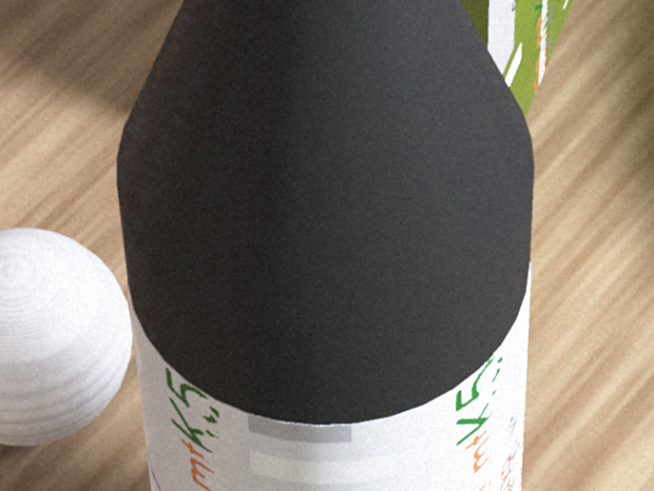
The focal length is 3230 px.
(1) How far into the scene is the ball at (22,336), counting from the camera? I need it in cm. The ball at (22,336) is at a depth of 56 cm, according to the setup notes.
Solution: 56 cm
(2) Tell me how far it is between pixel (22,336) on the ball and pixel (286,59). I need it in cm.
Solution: 15.9 cm
